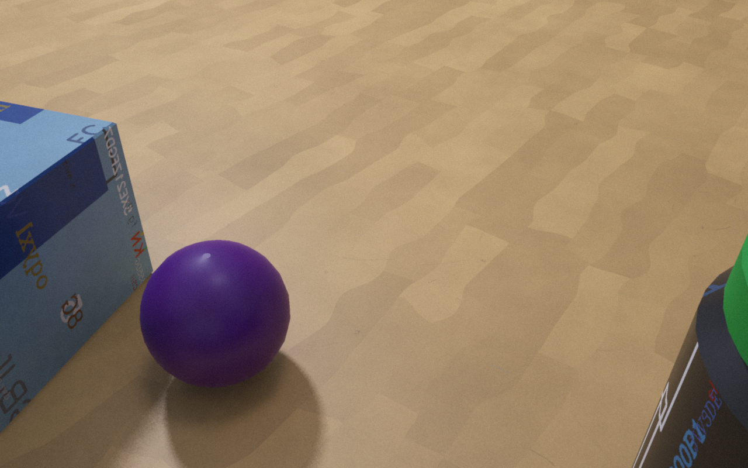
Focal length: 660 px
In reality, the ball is 5 centimetres wide.
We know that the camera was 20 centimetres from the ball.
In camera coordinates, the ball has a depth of 20 centimetres.
